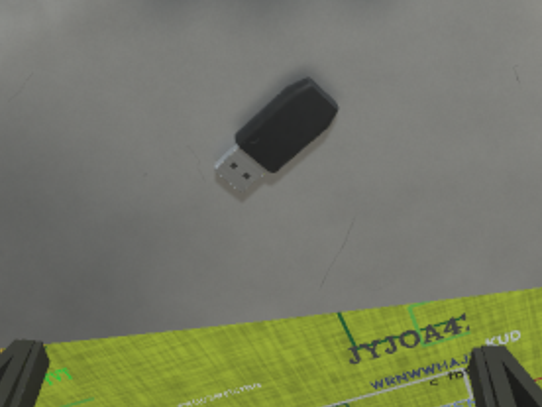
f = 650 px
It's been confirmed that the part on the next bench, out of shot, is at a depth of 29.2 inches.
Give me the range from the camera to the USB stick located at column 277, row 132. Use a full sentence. The camera is separated from the USB stick located at column 277, row 132 by 7.5 inches.
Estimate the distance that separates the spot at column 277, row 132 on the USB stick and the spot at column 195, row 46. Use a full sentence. The Euclidean distance from the spot at column 277, row 132 on the USB stick to the spot at column 195, row 46 measures 1.4 inches.
